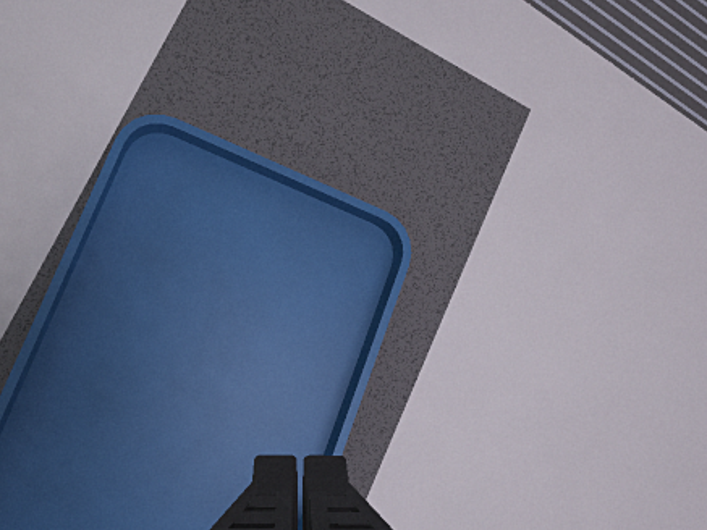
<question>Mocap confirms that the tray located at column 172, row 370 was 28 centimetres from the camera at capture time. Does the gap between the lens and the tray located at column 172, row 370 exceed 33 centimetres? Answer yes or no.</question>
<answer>No</answer>
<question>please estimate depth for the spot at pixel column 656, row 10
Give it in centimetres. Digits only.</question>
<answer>108</answer>
